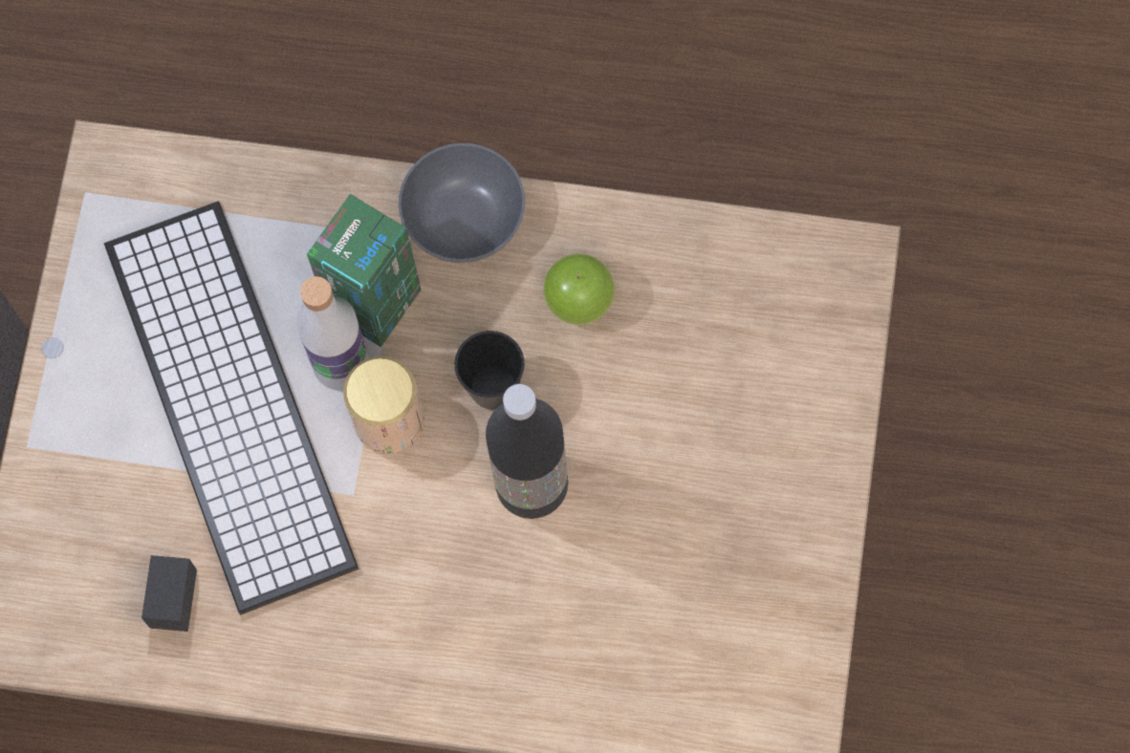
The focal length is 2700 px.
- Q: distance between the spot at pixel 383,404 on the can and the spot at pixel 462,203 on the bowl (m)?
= 0.29
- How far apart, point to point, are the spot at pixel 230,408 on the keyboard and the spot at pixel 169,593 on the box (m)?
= 0.21
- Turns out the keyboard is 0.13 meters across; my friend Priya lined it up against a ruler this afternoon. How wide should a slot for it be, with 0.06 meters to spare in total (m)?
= 0.19
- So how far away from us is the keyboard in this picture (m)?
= 2.85
